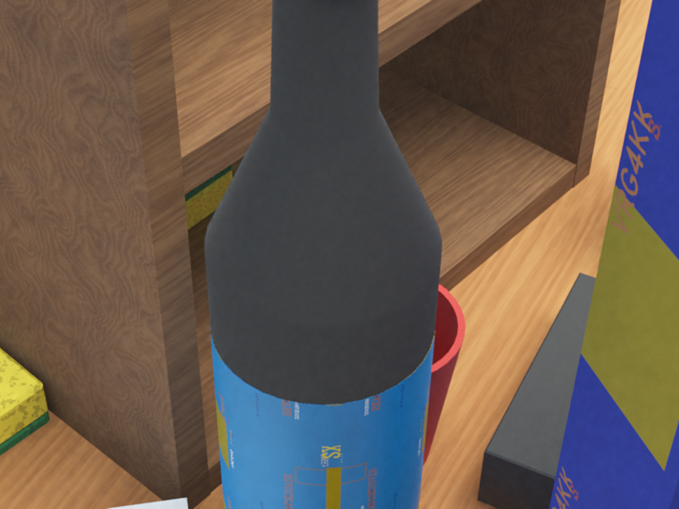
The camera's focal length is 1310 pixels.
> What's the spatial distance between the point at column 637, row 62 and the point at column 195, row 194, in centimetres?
Around 31.9 cm
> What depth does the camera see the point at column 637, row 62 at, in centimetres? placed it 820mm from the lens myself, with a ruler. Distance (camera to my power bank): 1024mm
82 cm
